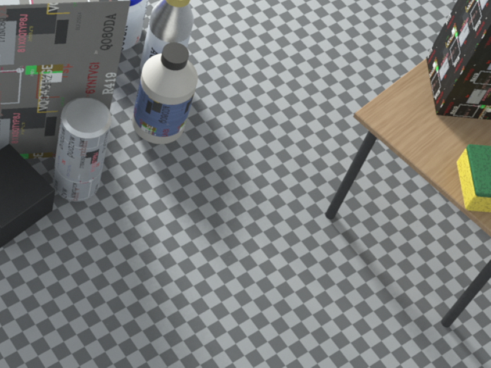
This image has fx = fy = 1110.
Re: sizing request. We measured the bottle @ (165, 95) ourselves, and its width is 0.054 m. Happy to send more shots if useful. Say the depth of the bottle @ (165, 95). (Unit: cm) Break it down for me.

Actual size ~ 5.4 cm (given)
Opposite edges: (139, 86), (192, 99)
Size in pixels = sqrt((192 - 139)**2 + (99 - 86)**2) = 55 px
Distance = focal length * actual size / size in pixels = 1110 * 5.4 / 55 = 109.0 cm
